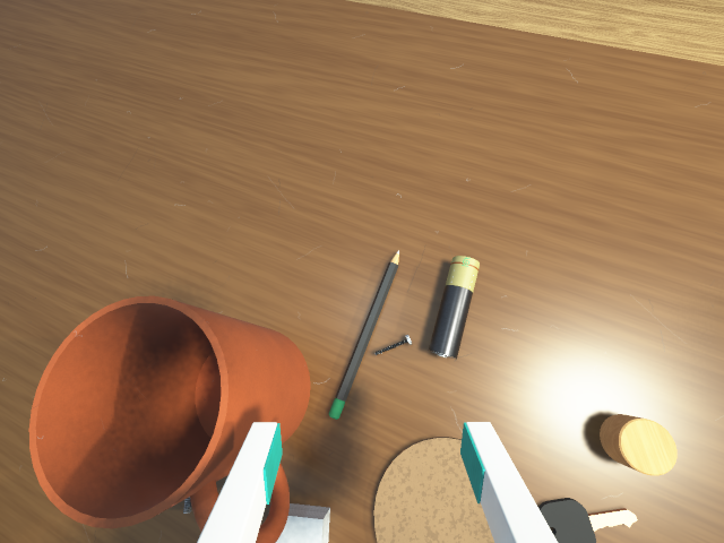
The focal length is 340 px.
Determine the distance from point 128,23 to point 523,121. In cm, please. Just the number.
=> 41.4
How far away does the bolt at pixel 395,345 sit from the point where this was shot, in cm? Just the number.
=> 22.7
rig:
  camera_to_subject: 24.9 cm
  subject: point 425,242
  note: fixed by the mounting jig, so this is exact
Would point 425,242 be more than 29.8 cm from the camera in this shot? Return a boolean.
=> False
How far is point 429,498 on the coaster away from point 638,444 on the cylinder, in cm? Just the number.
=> 11.6
